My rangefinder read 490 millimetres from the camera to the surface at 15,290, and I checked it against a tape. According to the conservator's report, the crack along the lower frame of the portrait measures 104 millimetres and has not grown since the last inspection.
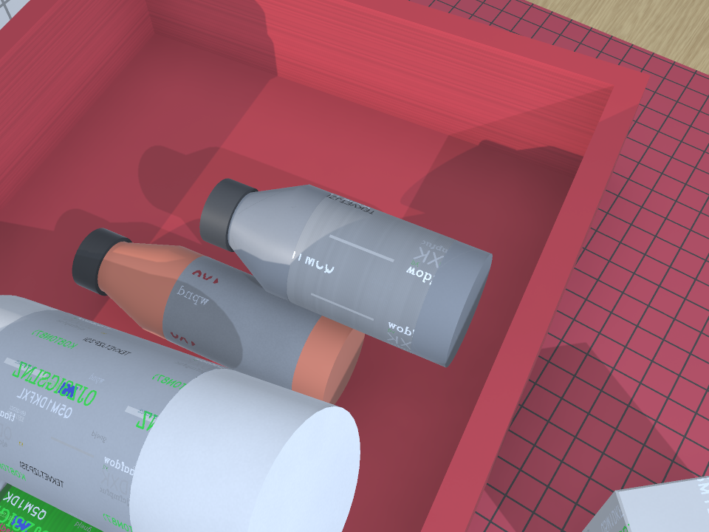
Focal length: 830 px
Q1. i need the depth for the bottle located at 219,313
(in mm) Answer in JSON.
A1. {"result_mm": 424}

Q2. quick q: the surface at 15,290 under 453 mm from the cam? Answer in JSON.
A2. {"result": false}

